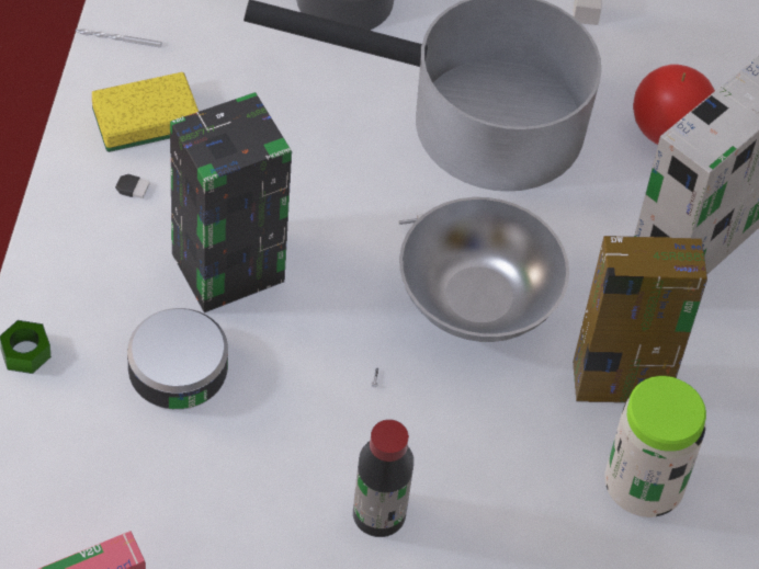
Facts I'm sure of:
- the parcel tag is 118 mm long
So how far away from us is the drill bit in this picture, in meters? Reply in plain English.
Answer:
2m from the camera.
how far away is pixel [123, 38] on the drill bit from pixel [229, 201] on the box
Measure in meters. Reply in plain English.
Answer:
I'd say 0.36m.
